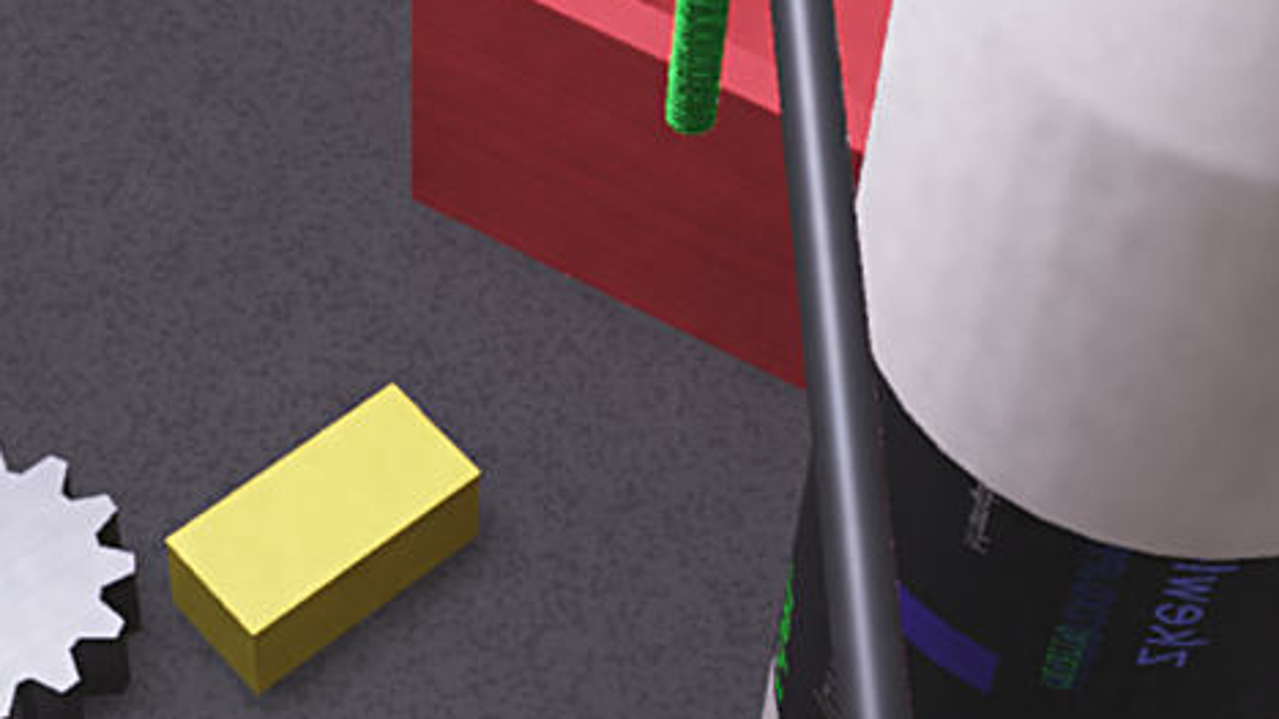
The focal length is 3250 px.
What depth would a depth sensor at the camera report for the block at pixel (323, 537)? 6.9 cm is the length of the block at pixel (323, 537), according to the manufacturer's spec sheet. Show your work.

Physical size: about 6.9 cm (your figure)
Opposite edges: (198, 627), (450, 444)
Size in the image = sqrt((450 - 198)^2 + (627 - 444)^2) = 311 px
Depth = focal length * physical size / size in the image = 3250 * 6.9 / 311 = 72.1 cm
